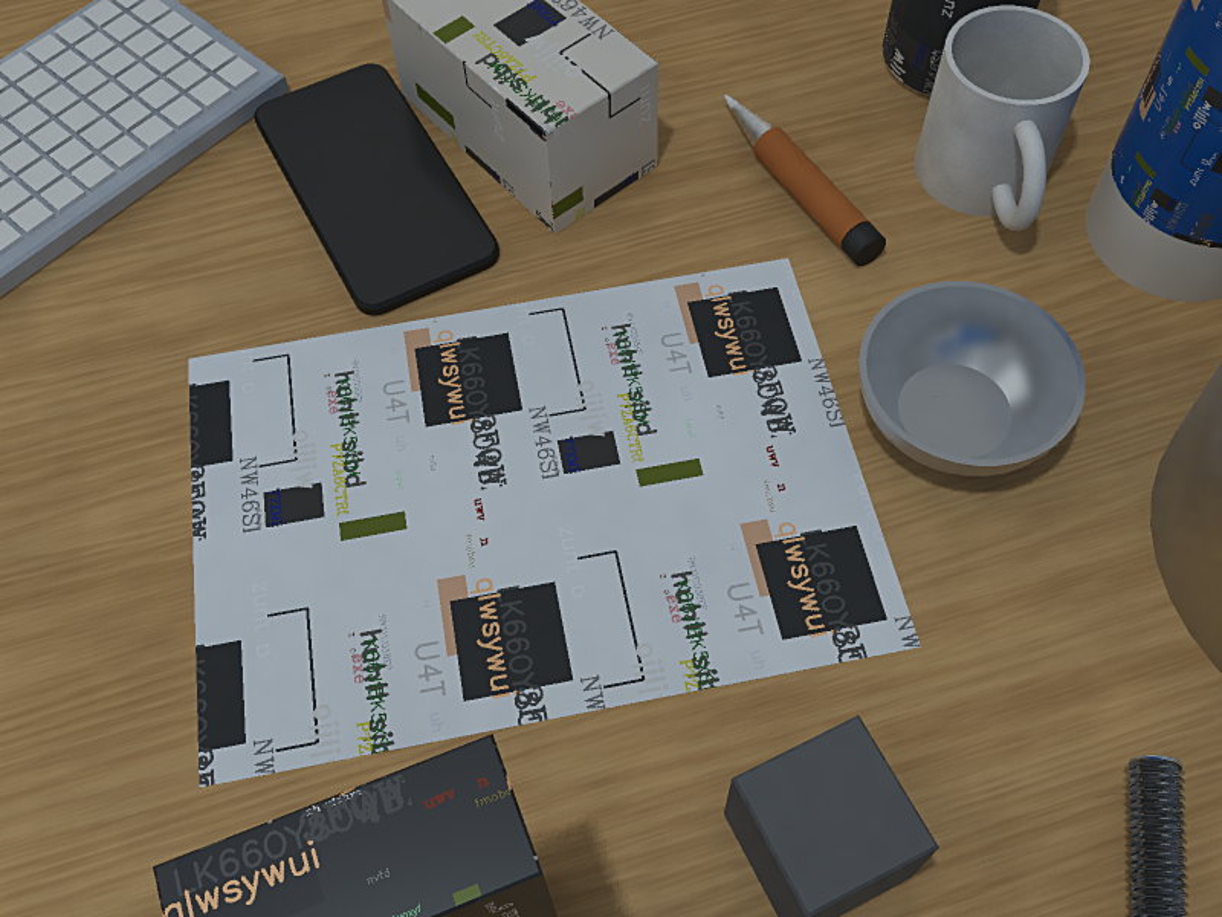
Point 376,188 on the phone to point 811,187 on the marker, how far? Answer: 222 mm
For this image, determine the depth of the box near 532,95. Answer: 576 mm
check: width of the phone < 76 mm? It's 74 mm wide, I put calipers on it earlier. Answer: Yes
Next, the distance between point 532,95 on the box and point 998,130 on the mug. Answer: 212 mm
